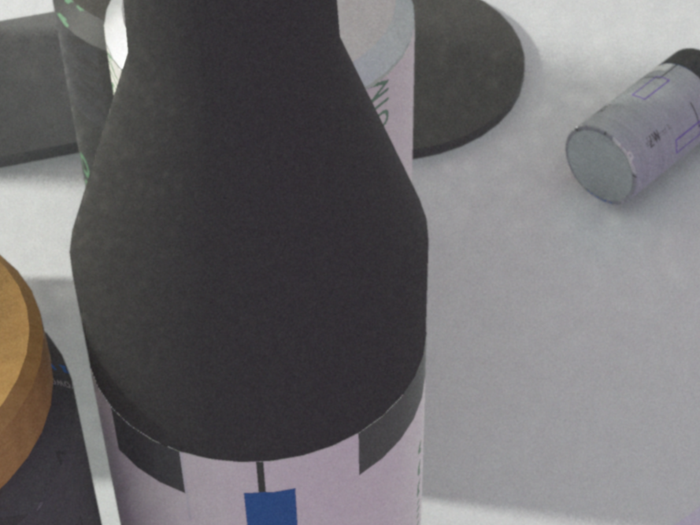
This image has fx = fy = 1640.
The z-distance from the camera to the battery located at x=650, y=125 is 18.4 in.
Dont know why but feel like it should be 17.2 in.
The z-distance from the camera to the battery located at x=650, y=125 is 18.4 in.
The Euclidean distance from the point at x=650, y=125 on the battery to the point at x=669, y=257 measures 1.5 in.
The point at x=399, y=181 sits 10.4 in from the camera.
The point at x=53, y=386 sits 11.1 in from the camera.
